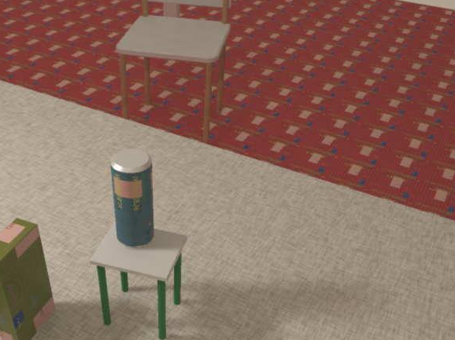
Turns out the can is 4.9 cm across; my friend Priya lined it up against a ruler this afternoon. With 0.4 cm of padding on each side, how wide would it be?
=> 5.7 cm
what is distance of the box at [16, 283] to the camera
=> 71.2 cm
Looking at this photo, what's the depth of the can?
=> 67.8 cm
